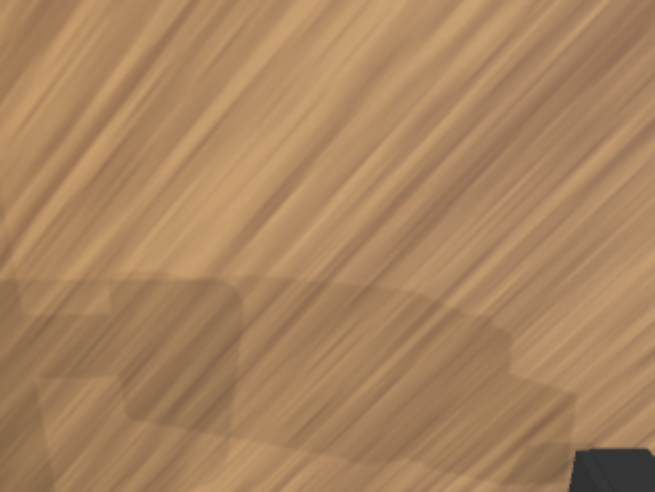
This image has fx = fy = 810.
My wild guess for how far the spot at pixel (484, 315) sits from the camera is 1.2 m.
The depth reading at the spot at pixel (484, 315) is 0.117 m.
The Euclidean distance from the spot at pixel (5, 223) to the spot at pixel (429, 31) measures 0.06 m.
